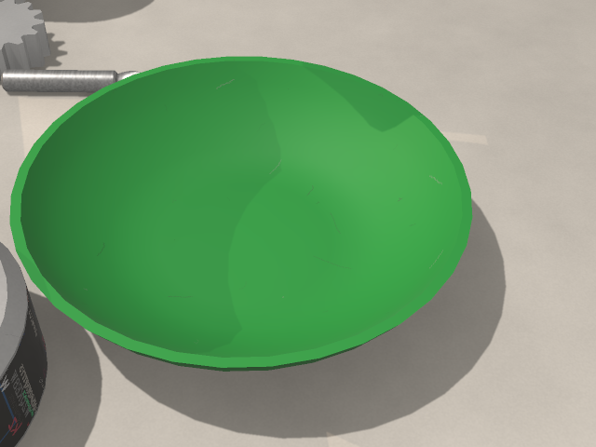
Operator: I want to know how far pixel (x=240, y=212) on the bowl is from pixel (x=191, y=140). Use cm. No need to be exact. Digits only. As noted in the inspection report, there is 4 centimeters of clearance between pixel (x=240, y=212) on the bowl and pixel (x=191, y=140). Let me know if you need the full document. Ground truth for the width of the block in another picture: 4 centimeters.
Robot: 4
